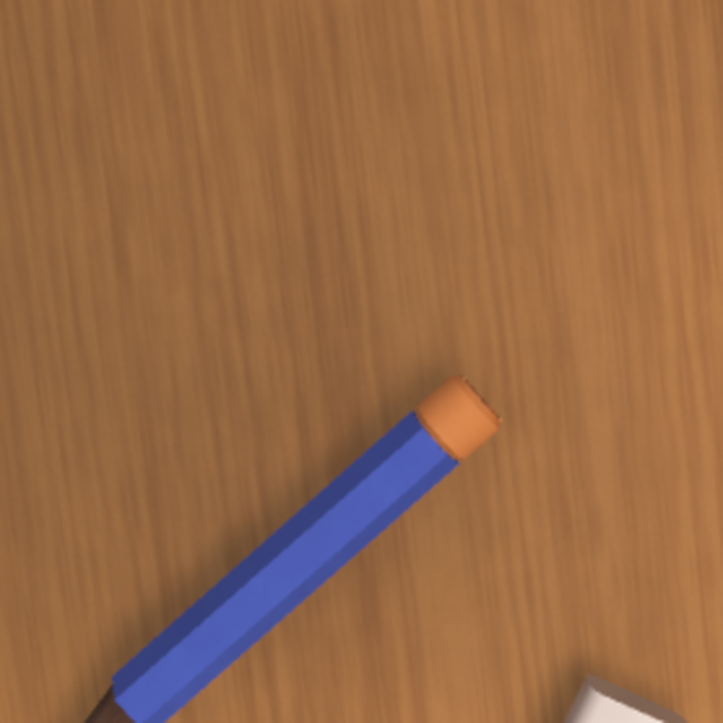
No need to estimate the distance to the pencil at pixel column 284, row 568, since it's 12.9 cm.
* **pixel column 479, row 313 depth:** 13.3 cm
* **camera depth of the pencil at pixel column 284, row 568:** 12.9 cm
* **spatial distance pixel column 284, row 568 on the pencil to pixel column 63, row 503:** 3 cm
